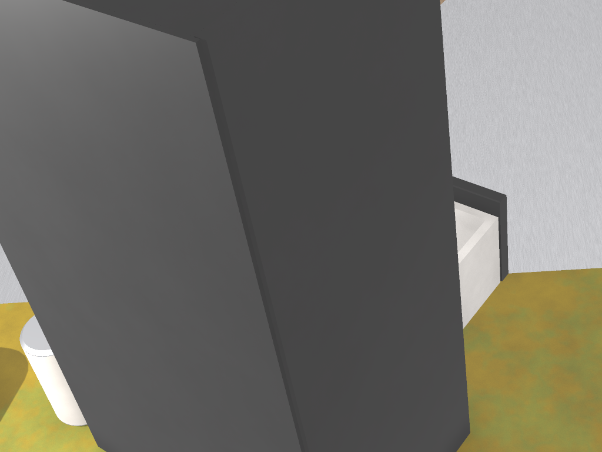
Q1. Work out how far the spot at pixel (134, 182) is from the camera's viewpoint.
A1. approx. 65.5 centimetres

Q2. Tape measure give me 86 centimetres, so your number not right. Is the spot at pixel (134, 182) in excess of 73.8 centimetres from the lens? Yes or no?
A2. yes

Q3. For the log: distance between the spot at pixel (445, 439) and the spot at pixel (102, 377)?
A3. approx. 42.1 centimetres

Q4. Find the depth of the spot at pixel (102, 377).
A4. approx. 121.8 centimetres

